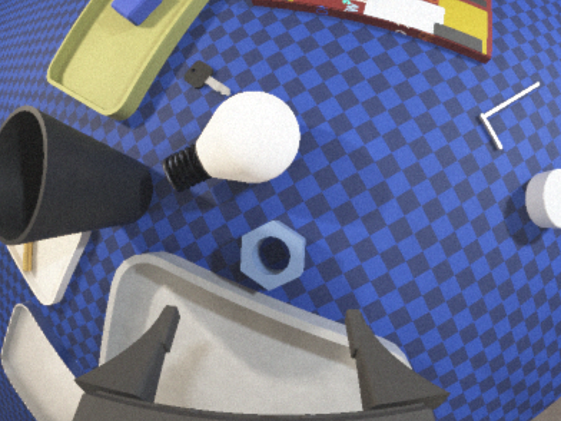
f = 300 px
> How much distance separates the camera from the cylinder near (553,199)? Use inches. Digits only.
5.9
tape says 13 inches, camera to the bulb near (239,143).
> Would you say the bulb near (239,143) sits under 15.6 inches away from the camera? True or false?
true
